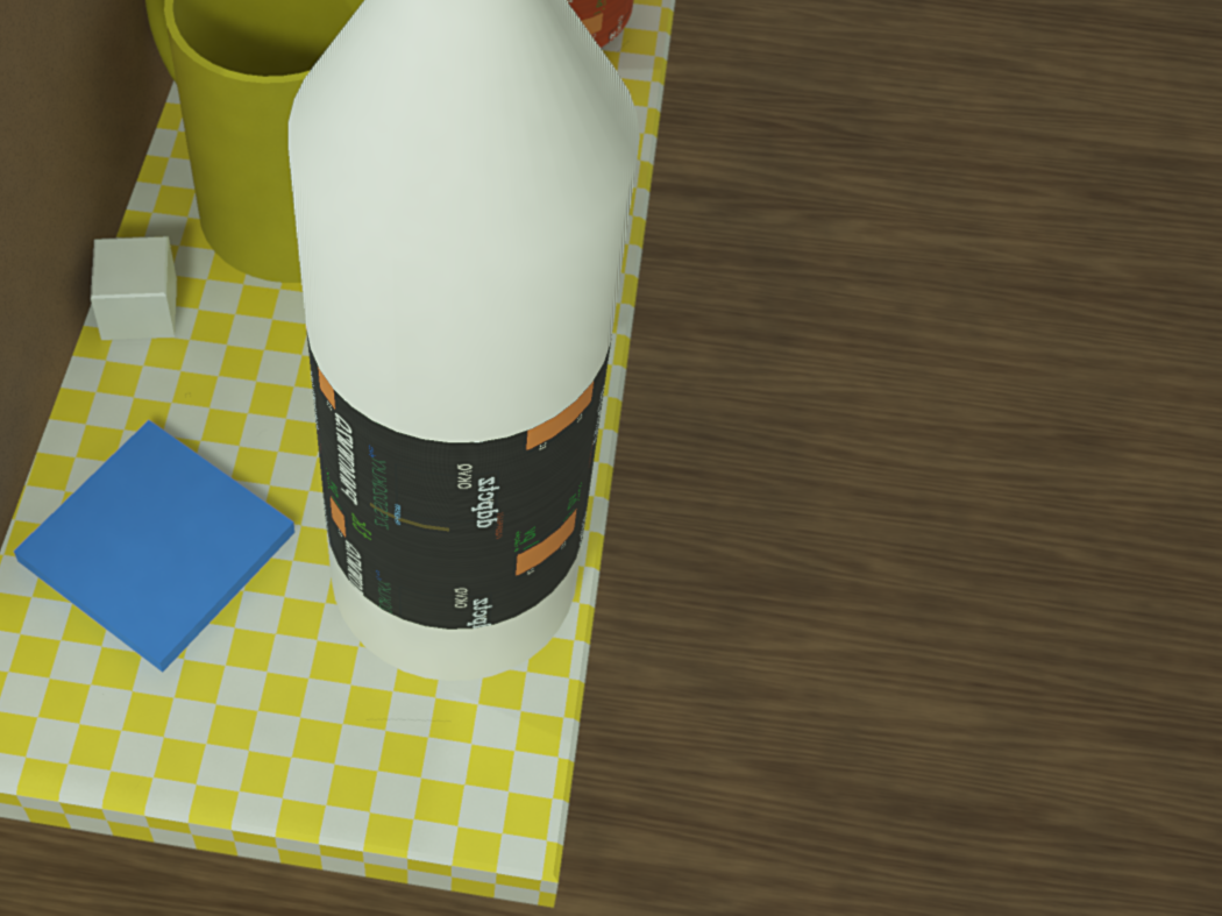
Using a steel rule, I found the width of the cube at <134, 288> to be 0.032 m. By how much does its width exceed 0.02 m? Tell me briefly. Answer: Going by the figure you gave, it's 0.012 m.
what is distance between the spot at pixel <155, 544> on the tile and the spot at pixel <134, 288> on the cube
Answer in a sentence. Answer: Going straight from the spot at pixel <155, 544> on the tile to the spot at pixel <134, 288> on the cube covers 0.102 m.
